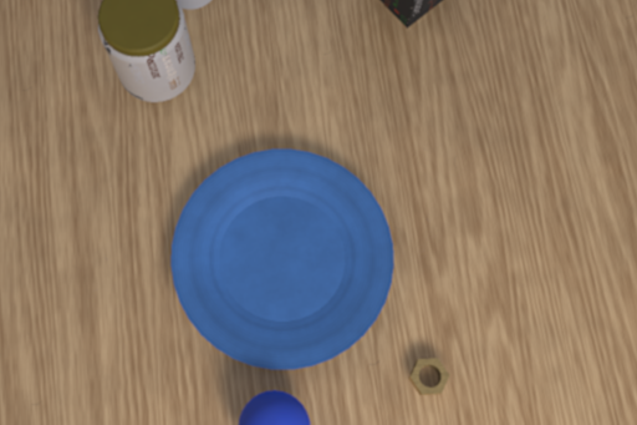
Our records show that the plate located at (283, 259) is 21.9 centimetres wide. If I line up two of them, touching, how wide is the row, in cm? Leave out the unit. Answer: 43.8
